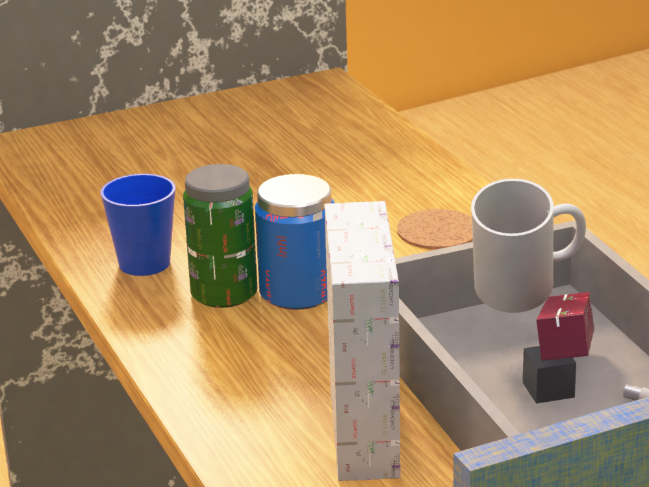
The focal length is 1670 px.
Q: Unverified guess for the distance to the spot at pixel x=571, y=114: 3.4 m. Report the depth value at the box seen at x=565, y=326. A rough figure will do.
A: 1.6 m.
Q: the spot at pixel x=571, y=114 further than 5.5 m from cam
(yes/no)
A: No.
